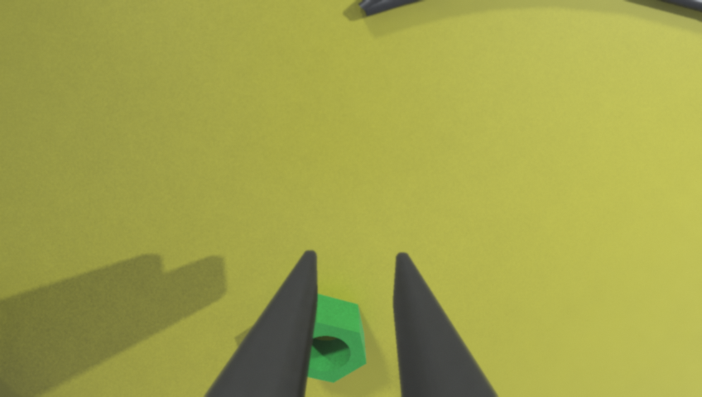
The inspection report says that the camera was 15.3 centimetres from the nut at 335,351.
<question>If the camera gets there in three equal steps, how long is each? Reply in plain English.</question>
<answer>It works out to 5.1 centimetres.</answer>
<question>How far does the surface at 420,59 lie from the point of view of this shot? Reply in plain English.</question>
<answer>Depth: 11.1 centimetres.</answer>
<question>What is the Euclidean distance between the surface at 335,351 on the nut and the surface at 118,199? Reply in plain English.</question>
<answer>It comes to 8.8 centimetres.</answer>
